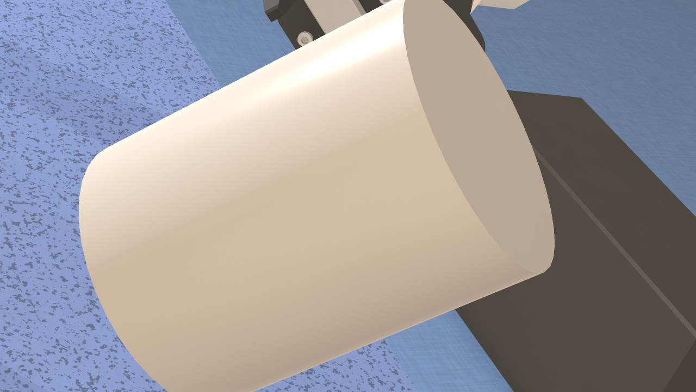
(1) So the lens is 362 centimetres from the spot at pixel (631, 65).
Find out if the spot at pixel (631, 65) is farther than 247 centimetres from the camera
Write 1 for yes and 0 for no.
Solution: 1
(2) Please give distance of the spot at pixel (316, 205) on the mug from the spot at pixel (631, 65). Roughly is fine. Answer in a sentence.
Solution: It comes to 335 centimetres.
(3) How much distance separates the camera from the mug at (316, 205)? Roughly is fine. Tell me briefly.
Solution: 37 centimetres.
